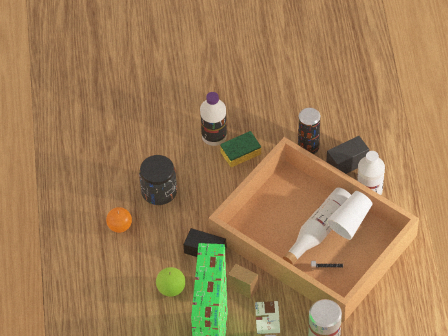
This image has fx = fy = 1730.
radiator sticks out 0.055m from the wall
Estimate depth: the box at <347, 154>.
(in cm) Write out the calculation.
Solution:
Physical span ≈ 10.0 cm
Opposite edges: (331, 164), (367, 146)
Apparent span = √((367 - 331)² + (164 - 146)²) = 40 px
Distance = focal length · physical span / apparent span = 1730 · 10.0 / 40 = 432.5 cm
